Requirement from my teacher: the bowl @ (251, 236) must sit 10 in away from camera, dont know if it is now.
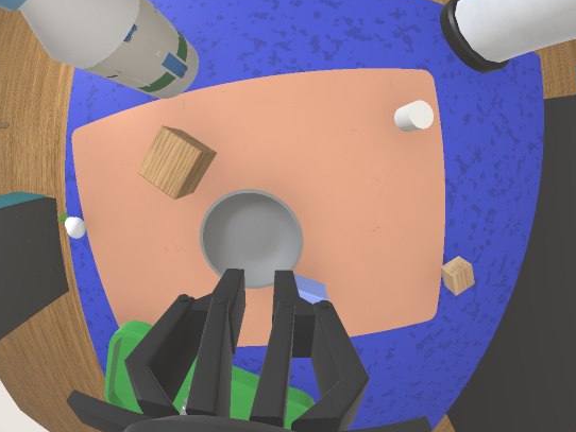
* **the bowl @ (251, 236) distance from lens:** 9 in
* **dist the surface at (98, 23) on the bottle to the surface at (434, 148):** 10 in
